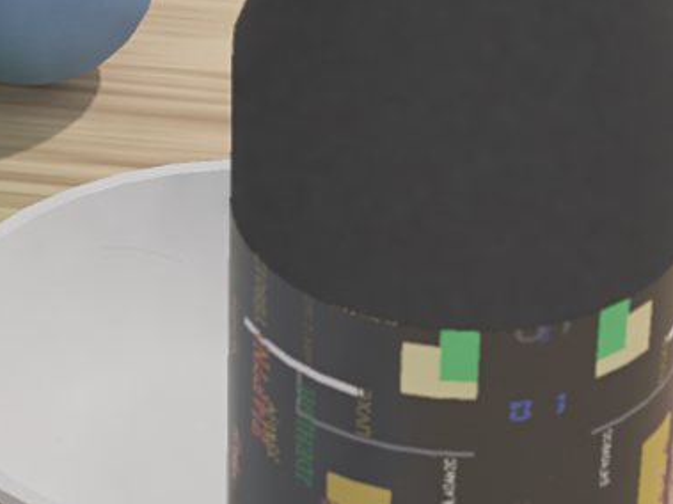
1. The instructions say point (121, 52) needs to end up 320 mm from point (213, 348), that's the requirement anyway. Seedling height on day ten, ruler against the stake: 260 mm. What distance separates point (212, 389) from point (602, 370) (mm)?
175
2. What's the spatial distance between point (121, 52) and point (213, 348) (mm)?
107
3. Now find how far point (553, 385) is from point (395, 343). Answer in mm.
21
